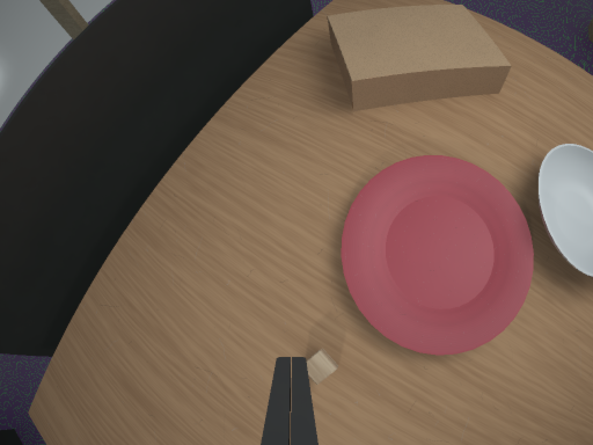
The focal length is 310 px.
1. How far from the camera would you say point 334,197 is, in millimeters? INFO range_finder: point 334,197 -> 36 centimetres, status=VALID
360 mm, going by the figure you gave.
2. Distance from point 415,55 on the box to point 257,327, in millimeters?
387 mm
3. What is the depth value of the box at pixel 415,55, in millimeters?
The depth is 339 mm.
